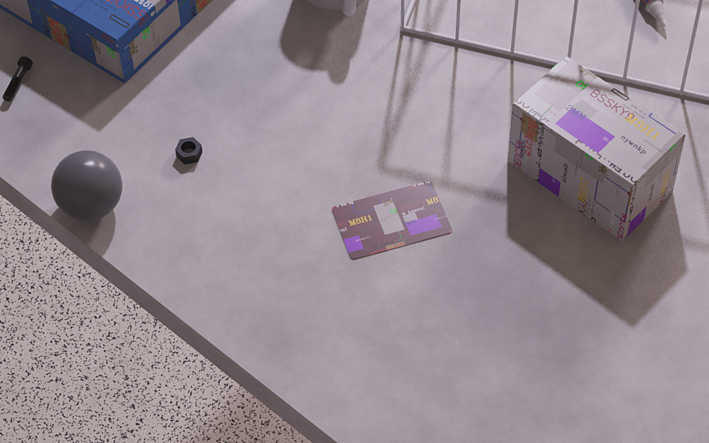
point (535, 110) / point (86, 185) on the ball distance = 0.36 metres
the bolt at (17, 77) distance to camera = 1.55 metres
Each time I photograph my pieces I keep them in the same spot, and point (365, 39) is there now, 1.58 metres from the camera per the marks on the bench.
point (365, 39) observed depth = 1.58 metres
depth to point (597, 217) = 1.46 metres
